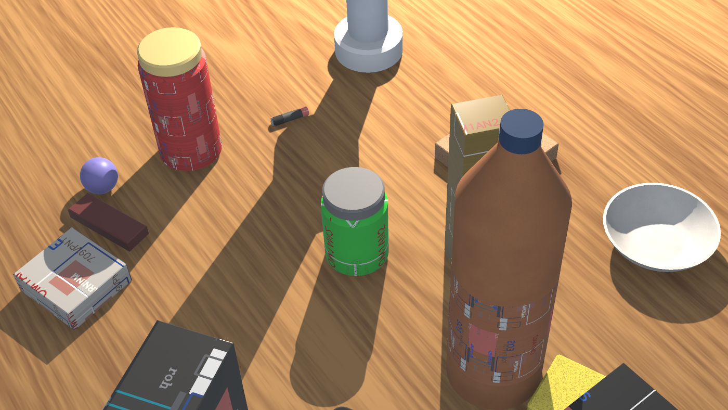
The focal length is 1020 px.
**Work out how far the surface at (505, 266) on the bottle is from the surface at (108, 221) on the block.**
0.476 m

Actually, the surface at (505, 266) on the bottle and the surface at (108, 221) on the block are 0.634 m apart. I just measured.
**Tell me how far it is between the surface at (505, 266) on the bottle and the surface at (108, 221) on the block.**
0.634 m

